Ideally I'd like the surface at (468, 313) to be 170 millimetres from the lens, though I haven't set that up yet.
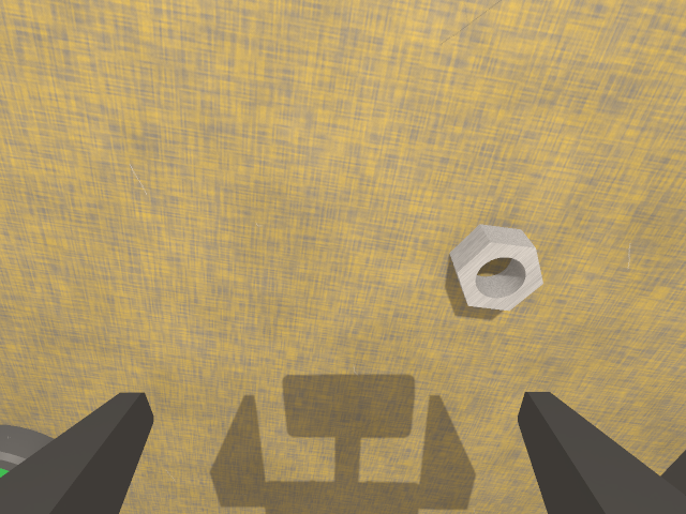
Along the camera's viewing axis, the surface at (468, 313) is 200 millimetres out.
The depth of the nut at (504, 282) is 181 millimetres.
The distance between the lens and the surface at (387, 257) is 185 millimetres.
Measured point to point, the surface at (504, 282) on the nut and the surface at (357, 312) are 71 millimetres apart.
